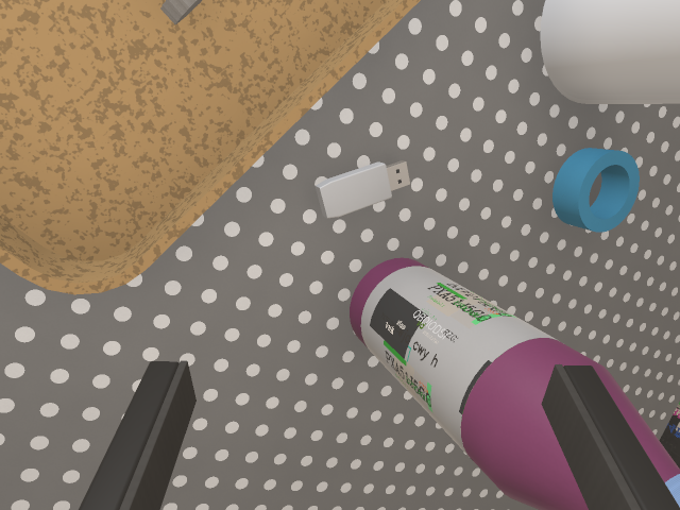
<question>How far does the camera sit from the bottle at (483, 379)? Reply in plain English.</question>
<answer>Along the camera's viewing axis, the bottle at (483, 379) is 0.159 metres out.</answer>
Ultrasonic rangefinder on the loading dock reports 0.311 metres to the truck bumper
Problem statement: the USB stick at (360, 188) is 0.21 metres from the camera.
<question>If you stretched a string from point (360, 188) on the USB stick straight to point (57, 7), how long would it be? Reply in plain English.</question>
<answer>The vector from point (360, 188) on the USB stick to point (57, 7) has a length of 0.127 metres.</answer>
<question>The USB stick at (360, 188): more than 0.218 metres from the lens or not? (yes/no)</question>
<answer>no</answer>
